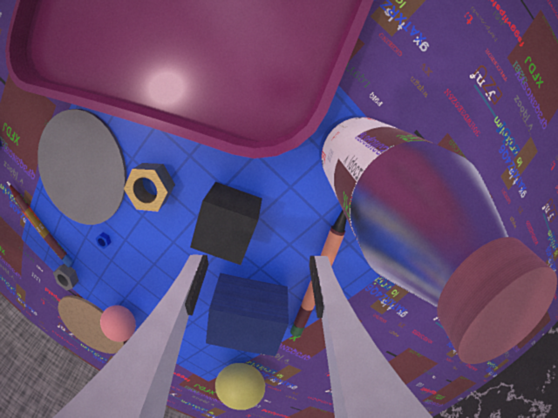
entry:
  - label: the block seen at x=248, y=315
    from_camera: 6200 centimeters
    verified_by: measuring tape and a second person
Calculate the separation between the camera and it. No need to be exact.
6200 centimeters can't be right. It looks like about 20 centimeters.
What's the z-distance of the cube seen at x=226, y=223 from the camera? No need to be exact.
about 17 centimeters
